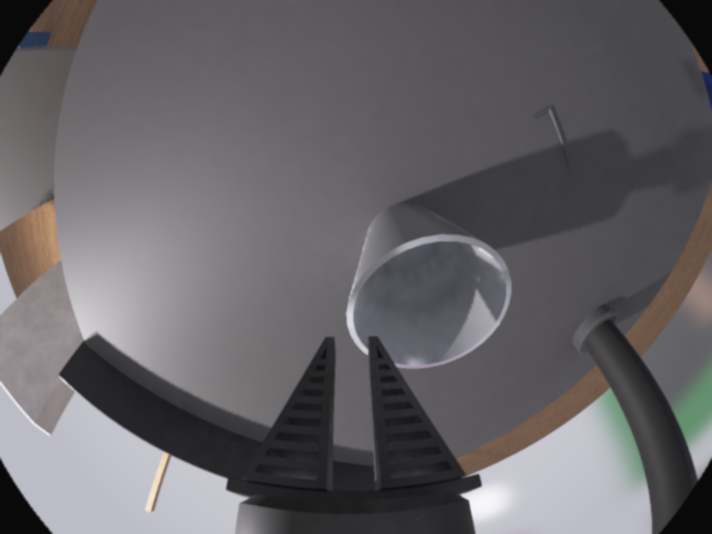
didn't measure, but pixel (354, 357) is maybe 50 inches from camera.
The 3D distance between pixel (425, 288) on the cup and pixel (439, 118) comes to 5.1 inches.
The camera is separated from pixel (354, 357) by 10.8 inches.
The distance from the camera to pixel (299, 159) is 6.6 inches.
